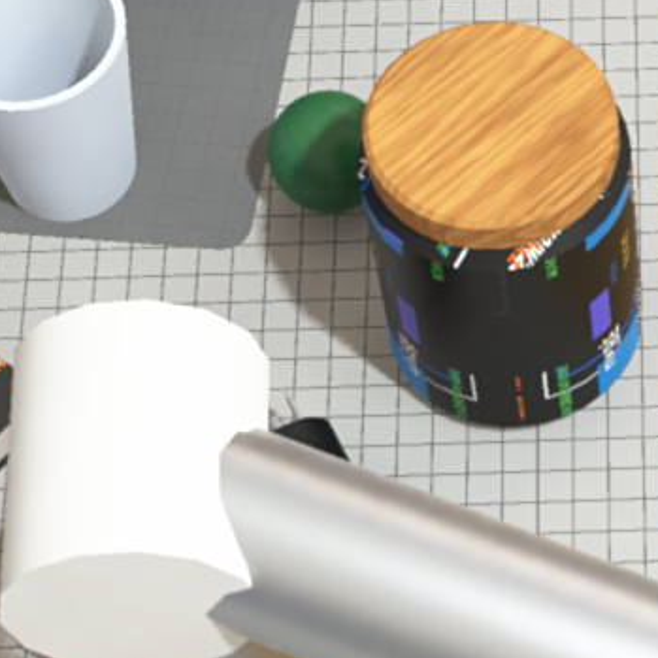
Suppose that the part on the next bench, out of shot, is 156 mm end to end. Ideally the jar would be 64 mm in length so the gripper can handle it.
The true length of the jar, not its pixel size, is 139 mm.
